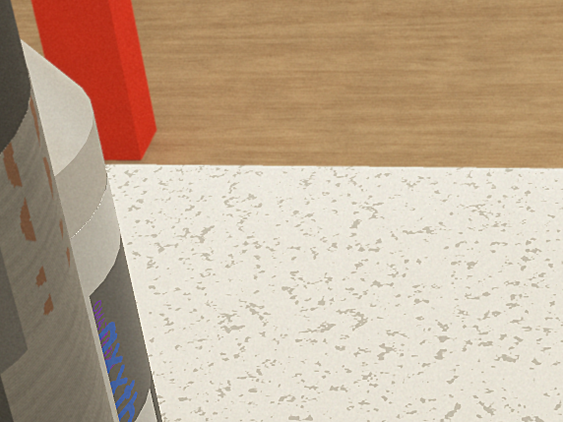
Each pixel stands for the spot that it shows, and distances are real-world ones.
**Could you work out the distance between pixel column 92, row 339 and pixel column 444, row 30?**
2.112 meters

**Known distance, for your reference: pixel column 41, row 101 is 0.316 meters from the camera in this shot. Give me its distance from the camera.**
0.316 meters

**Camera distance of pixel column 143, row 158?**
2.16 meters

